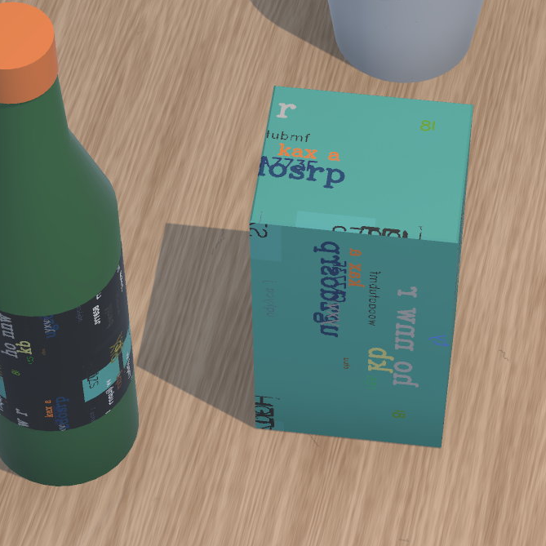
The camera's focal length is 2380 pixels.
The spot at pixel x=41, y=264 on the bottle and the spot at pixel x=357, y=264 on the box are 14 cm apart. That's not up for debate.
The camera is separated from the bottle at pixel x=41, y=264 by 101 cm.
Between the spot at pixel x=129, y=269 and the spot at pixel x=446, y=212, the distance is 24 cm.
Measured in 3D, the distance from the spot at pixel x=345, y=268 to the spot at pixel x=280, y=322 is 5 cm.
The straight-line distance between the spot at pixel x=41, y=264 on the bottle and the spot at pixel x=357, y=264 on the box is 14 cm.
